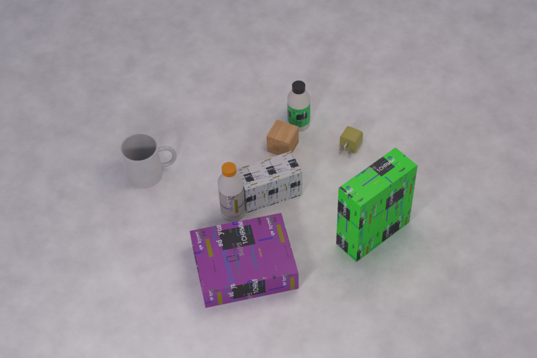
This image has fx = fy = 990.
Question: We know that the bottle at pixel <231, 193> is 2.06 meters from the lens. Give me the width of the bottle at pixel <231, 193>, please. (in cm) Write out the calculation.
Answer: Distance = 206.0 cm (from the question)
Edge pixels: (219, 193), (243, 190)
Size in the image = √((243 - 219)² + (193 - 190)²) = 24 px
Real size = distance × size in the image / focal length = 206.0 × 24 / 990 = 5.0 cm
